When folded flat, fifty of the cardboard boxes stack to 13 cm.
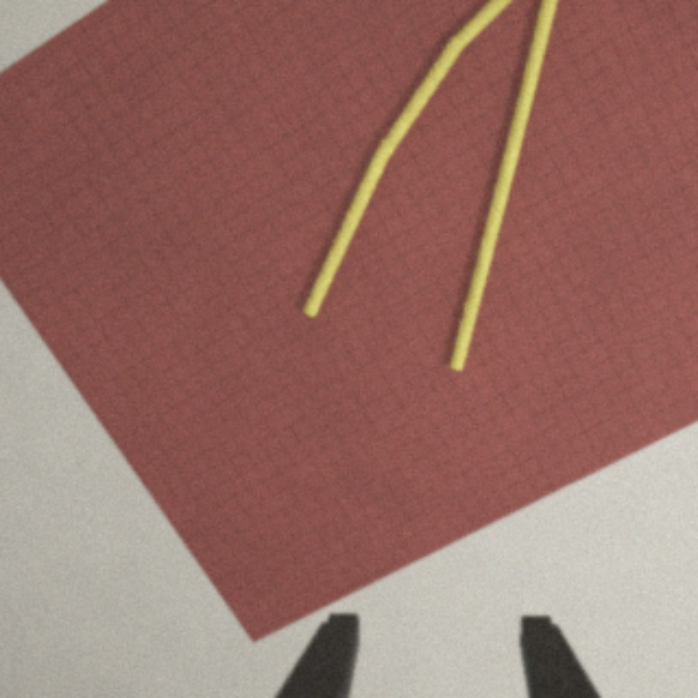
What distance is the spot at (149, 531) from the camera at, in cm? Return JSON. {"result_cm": 39.4}
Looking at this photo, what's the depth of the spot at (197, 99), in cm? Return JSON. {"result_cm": 34}
